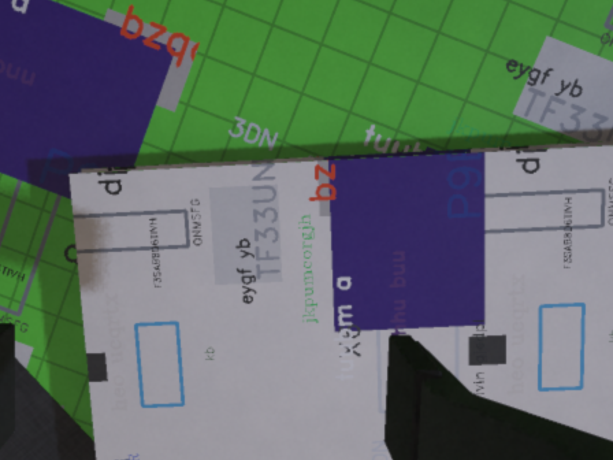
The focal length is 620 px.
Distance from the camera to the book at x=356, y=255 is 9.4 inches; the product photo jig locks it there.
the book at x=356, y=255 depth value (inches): 9.4
